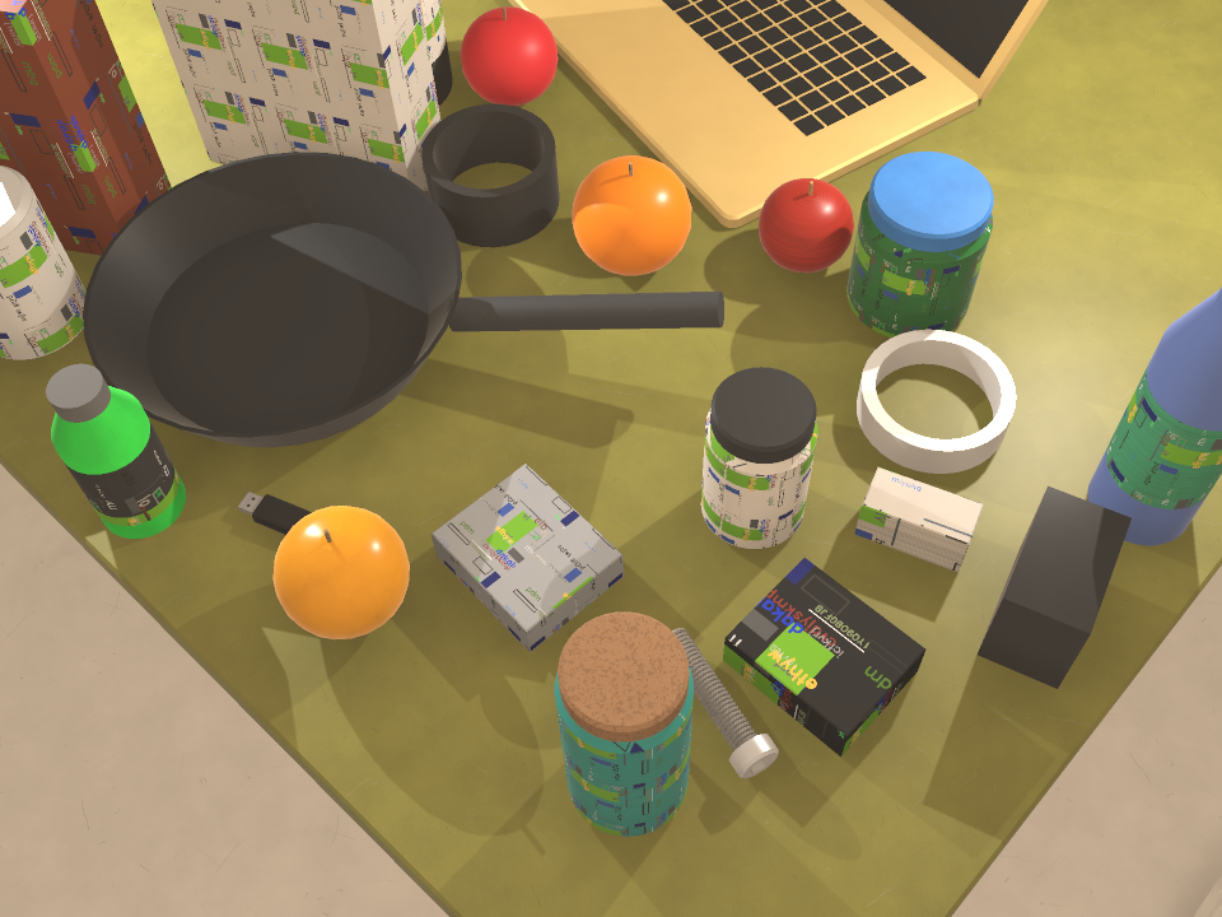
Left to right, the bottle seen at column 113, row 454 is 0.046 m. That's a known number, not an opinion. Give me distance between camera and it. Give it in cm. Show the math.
True size ≈ 4.6 cm (as stated)
Edges: (71, 472), (152, 427)
Size in pixels = √((152 - 71)² + (472 - 427)²) = 93 px
Focal length ≈ 1330 px
Depth = focal length · true size / size in pixels = 1330 · 4.6 / 93 = 65.8 cm
